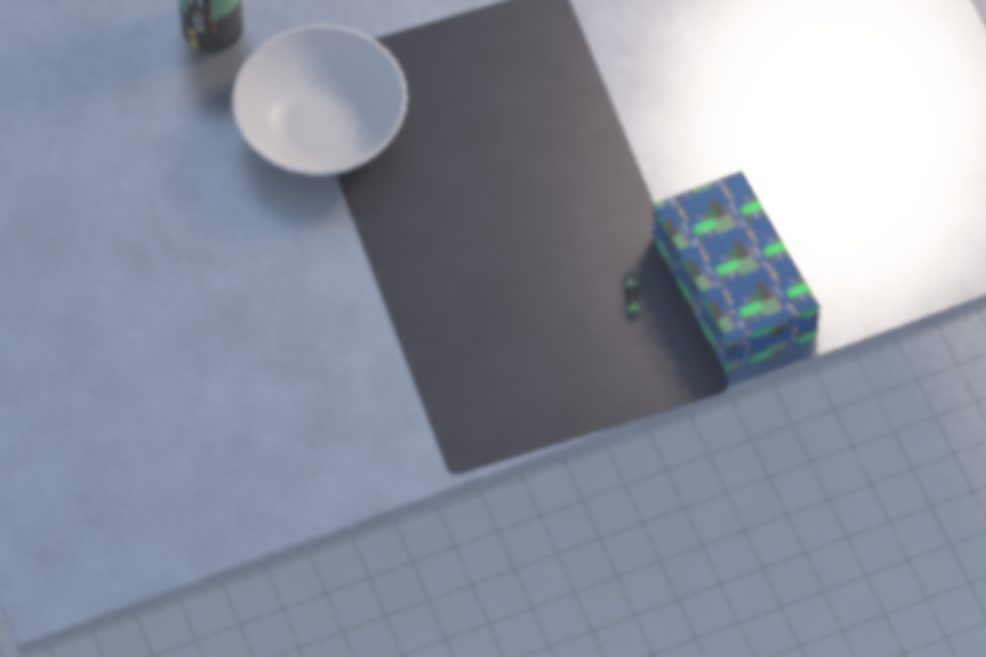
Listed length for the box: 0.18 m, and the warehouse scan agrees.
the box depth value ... 4.5 m
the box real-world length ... 0.18 m
